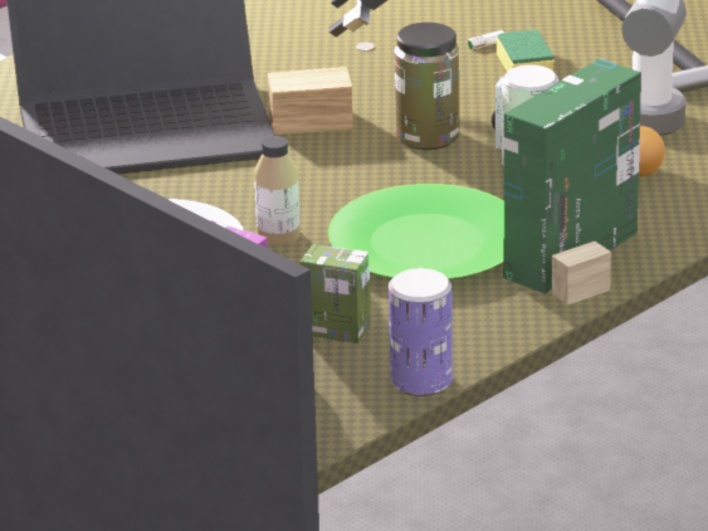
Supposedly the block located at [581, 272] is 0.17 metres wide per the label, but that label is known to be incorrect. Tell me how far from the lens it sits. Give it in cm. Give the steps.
True span: about 6.7 cm
Endpoints: (552, 282), (610, 263)
Span in the image = sqrt((610 - 552)^2 + (282 - 263)^2) = 61 px
Focal length: about 2890 px
Depth = focal length * true span / span in the image = 2890 * 6.7 / 61 = 317.4 cm
